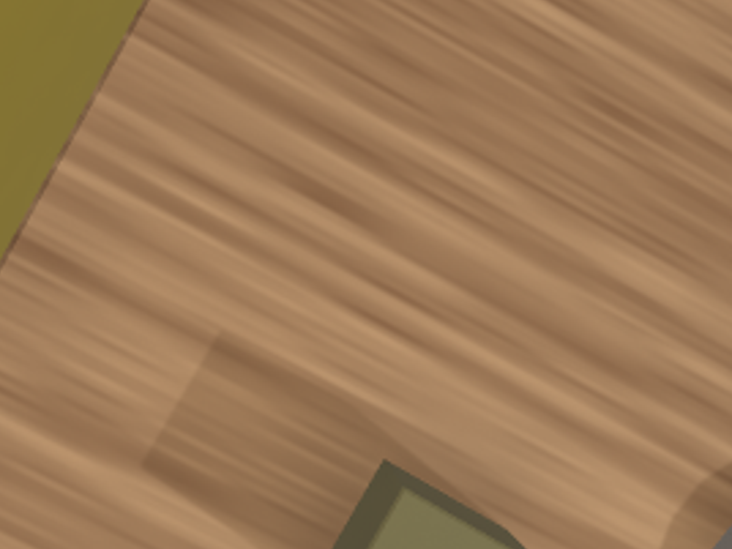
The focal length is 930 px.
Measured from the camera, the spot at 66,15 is 27 inches away.
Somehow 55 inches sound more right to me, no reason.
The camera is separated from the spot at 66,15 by 27 inches.
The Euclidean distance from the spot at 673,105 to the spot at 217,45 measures 5 inches.
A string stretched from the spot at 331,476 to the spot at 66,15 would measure 21 inches.
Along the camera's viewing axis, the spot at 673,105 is 10 inches out.
